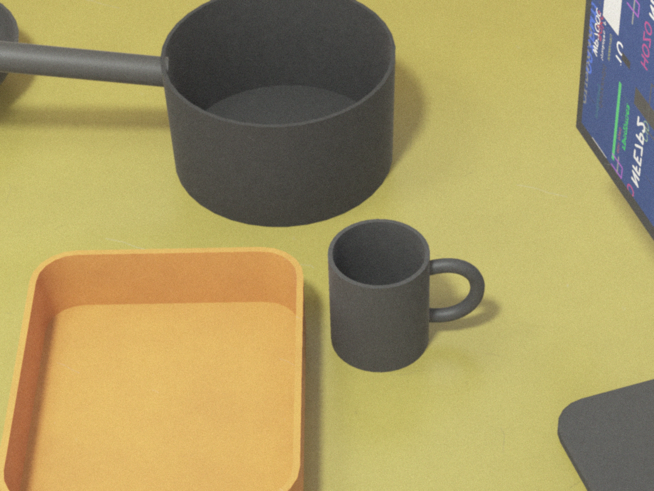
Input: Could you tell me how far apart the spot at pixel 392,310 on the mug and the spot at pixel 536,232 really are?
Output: 18 cm
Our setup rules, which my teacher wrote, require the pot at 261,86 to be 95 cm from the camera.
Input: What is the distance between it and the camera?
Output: 145.1 cm
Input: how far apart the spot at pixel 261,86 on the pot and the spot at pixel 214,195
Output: 14.8 cm
